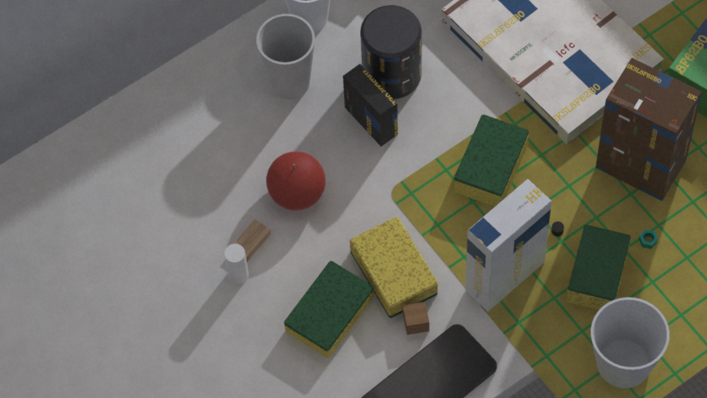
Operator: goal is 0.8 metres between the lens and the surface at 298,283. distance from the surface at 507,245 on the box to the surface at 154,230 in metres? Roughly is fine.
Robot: 0.5 metres.
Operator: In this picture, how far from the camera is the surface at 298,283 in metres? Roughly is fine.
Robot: 2.7 metres.
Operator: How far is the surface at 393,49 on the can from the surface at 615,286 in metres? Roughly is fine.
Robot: 0.4 metres.
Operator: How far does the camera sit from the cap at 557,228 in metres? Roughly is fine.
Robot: 2.7 metres.
